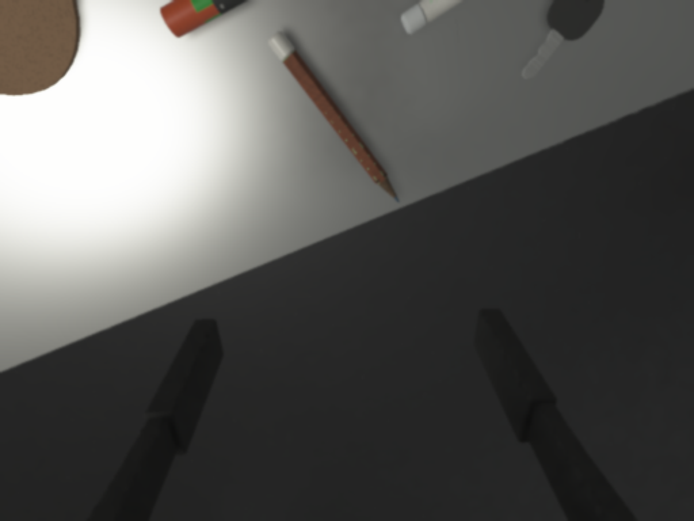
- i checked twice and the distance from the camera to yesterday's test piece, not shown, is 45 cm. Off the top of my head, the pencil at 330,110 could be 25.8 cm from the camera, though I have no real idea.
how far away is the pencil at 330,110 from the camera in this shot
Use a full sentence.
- The distance from the camera to the pencil at 330,110 is 21.5 cm.
